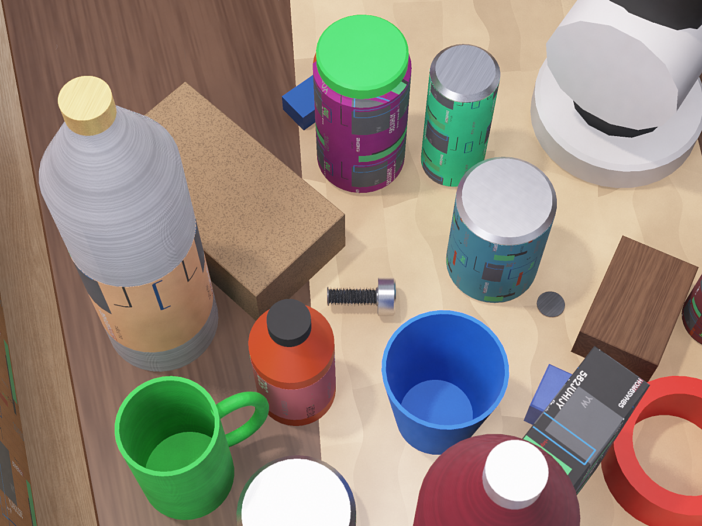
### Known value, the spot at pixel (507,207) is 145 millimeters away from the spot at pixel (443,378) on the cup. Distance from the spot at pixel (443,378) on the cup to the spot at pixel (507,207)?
145 millimeters

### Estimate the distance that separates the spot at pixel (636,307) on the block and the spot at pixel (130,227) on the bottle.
400 millimeters

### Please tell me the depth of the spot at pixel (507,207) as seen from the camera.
868 millimeters

